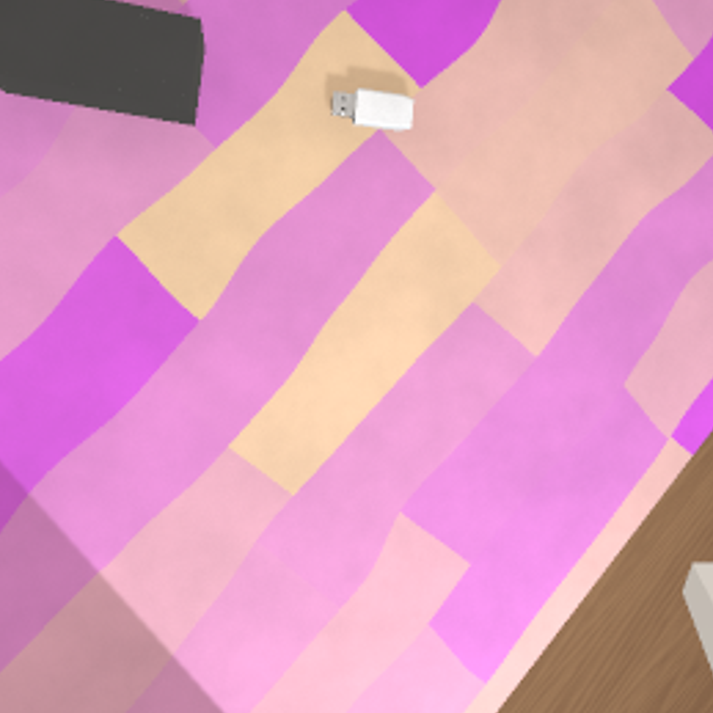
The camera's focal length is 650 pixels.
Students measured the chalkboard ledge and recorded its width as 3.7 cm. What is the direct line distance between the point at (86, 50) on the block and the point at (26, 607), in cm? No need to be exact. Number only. 27
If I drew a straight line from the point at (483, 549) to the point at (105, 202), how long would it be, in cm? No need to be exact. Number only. 28
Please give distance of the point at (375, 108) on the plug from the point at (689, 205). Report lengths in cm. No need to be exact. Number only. 21
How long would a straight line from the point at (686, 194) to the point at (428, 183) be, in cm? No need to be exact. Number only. 17
